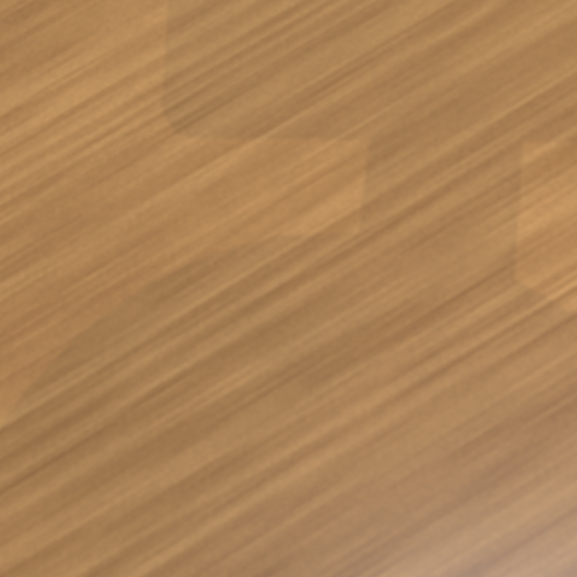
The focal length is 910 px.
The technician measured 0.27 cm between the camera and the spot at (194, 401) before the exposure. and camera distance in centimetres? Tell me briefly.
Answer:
About 10.5 cm, going by the photo. Is 0.27 cm a typo?
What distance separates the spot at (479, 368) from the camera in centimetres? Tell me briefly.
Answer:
10 cm.
